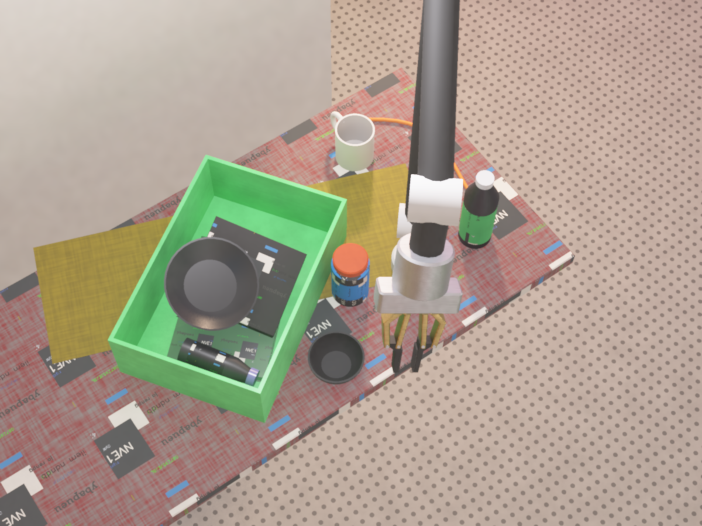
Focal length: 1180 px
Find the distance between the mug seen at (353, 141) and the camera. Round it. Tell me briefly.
Close to 7 feet.
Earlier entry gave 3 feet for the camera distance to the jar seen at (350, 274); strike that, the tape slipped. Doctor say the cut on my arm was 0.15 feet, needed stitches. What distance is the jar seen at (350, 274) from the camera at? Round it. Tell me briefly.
Close to 6 feet.
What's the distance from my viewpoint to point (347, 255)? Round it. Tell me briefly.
The camera is 6 feet from point (347, 255).
